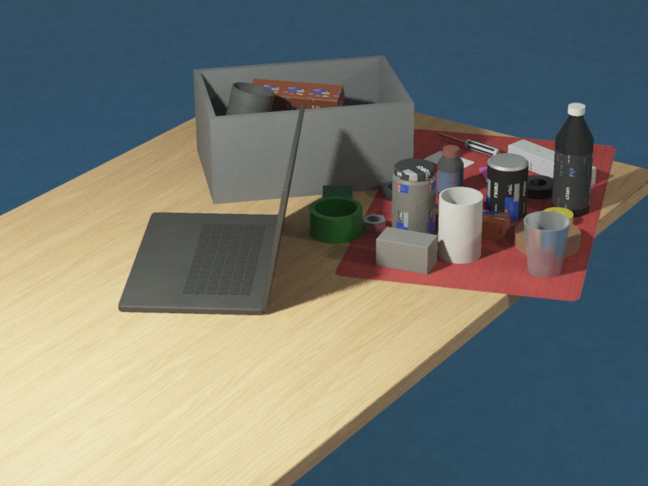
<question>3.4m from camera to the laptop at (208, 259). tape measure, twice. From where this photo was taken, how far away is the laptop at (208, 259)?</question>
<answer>3.4m.</answer>
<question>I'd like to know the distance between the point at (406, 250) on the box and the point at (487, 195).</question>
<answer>0.3m.</answer>
